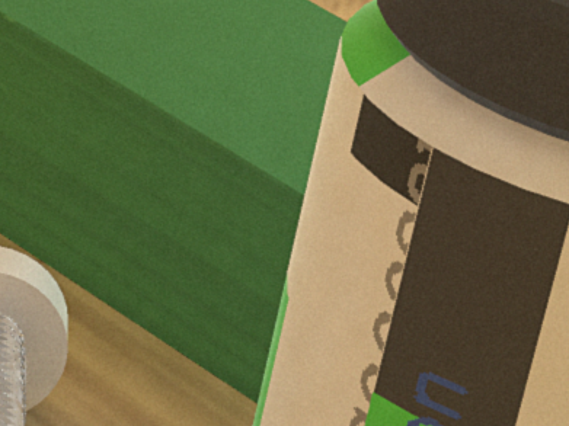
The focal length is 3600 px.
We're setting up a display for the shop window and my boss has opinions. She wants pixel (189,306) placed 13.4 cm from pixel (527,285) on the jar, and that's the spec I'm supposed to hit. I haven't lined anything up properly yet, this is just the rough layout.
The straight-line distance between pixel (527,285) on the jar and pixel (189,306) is 11.4 cm.
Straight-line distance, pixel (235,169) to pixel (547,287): 10.4 cm.
